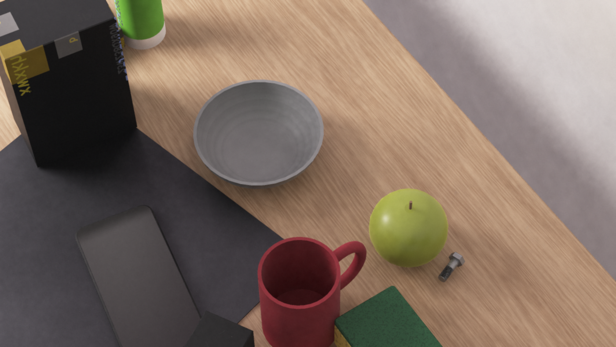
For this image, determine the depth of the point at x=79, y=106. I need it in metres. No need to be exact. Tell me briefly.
The camera is separated from the point at x=79, y=106 by 1.23 m.

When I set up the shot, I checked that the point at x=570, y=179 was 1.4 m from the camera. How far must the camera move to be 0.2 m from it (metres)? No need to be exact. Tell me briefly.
That comes to 1.2 m.

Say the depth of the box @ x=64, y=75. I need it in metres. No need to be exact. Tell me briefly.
The distance between the lens and the box @ x=64, y=75 is 1.16 m.

